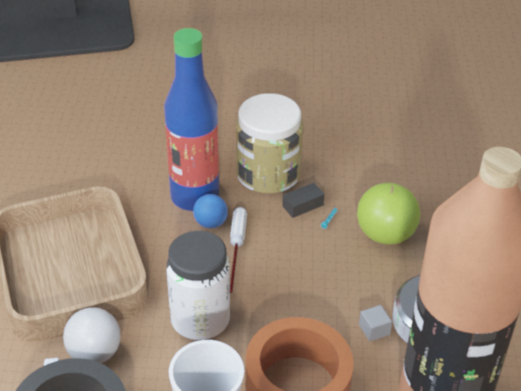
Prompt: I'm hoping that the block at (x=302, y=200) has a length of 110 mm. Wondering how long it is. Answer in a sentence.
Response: The overall length of the block at (x=302, y=200) works out to 49 mm.

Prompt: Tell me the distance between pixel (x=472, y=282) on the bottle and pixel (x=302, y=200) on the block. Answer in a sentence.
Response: The 3D distance between pixel (x=472, y=282) on the bottle and pixel (x=302, y=200) on the block comes to 374 mm.

